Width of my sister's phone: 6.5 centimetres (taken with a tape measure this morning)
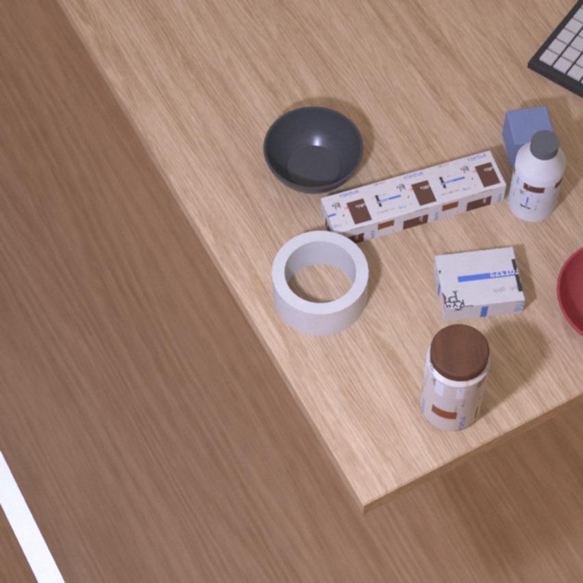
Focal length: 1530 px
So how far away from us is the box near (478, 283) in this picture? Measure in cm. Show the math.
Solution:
Actual size ≈ 9.0 cm
Endpoints: (437, 288), (520, 278)
Size in pixels = sqrt((520 - 437)^2 + (288 - 278)^2) = 84 px
Depth = focal length * actual size / size in pixels = 1530 * 9.0 / 84 = 163.9 cm
